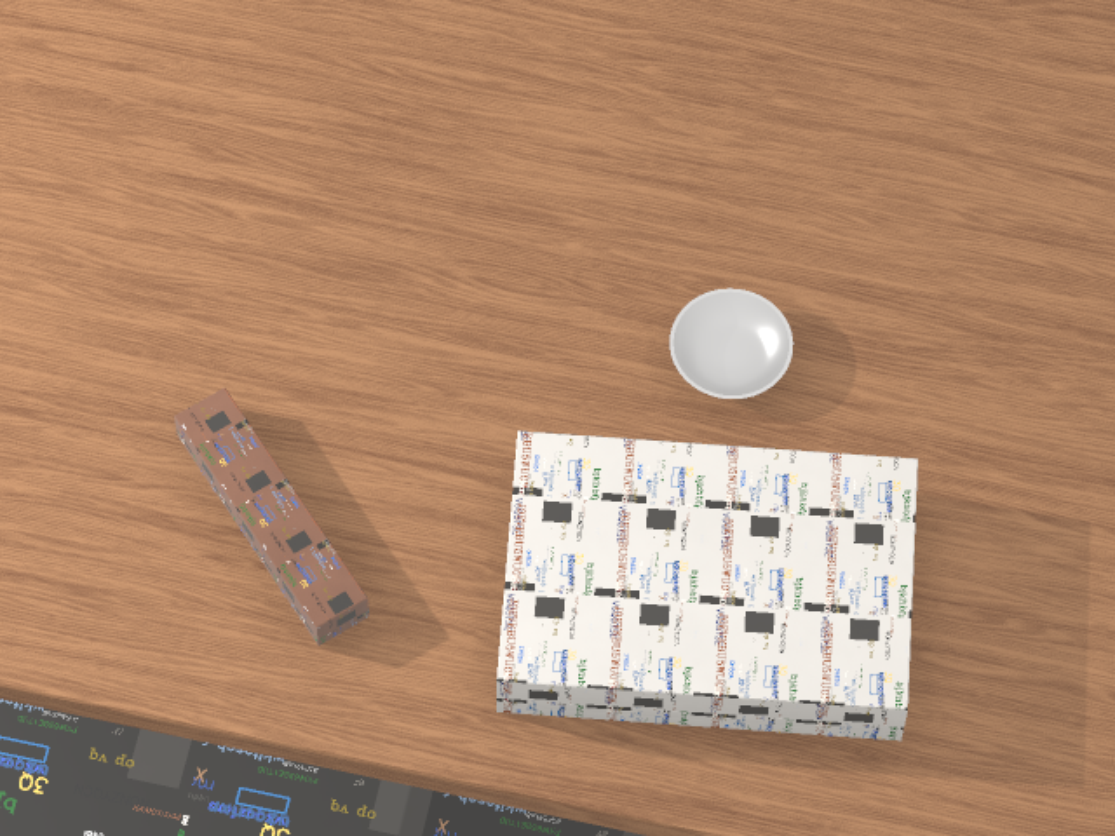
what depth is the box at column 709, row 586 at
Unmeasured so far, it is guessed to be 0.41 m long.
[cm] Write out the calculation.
Physical size: about 29.9 cm
Endpoints: (506, 571), (911, 599)
Size in the image = sqrt((911 - 506)^2 + (599 - 571)^2) = 406 px
Focal length: about 4440 px
Distance = focal length * physical size / size in the image = 4440 * 29.9 / 406 = 327.0 cm
